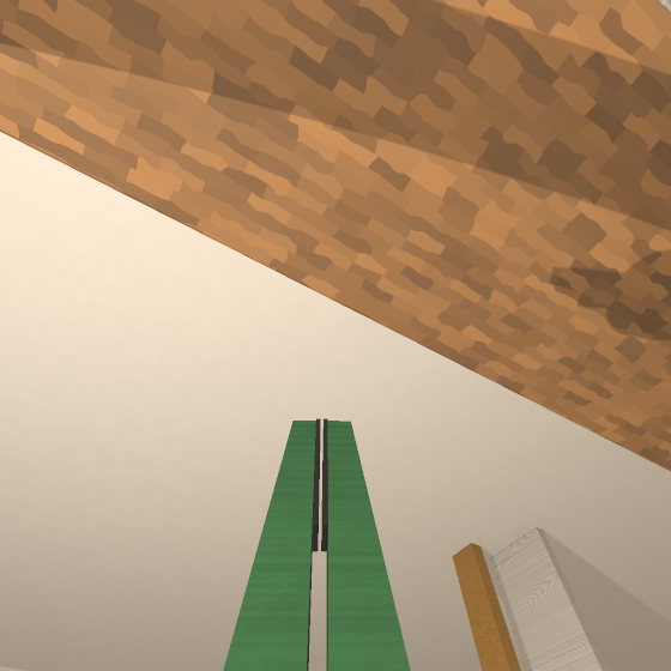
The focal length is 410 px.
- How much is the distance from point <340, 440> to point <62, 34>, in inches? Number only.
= 10.1
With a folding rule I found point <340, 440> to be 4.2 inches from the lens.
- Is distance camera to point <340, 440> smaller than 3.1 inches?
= no
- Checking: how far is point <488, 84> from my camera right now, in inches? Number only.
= 9.1
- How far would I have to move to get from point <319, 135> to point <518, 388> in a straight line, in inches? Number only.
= 10.5
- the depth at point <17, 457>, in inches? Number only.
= 68.3
